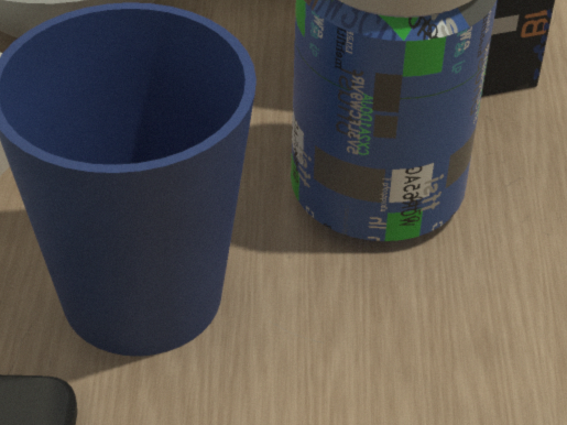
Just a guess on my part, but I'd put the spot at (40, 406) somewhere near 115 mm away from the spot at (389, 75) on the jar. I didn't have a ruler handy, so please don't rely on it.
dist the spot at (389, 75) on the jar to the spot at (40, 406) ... 140 mm.
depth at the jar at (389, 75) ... 362 mm.
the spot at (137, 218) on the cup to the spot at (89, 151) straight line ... 66 mm.
